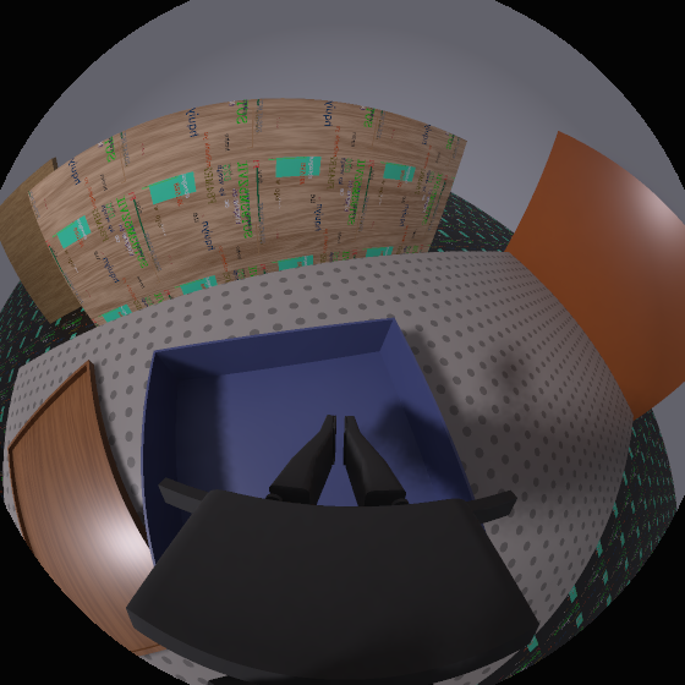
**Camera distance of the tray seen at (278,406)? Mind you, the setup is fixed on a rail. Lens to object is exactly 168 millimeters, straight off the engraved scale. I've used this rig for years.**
168 millimeters

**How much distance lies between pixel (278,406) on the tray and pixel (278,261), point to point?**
485 millimeters

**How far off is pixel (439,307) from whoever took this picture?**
269 millimeters

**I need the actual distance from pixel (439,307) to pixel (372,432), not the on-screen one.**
180 millimeters

